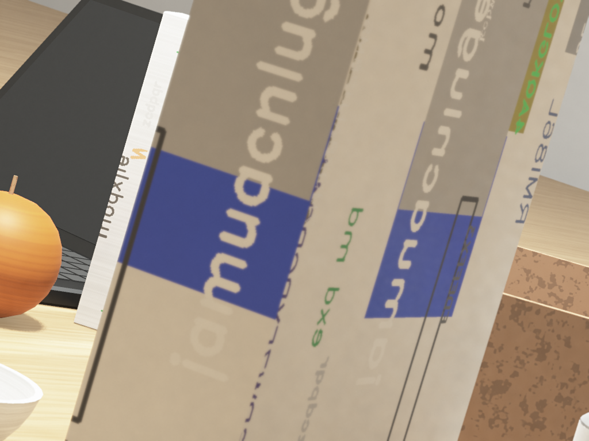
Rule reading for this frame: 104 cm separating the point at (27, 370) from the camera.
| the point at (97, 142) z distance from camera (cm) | 142 |
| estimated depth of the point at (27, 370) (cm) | 104 |
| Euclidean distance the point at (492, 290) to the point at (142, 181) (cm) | 16 |
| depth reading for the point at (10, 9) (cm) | 394 |
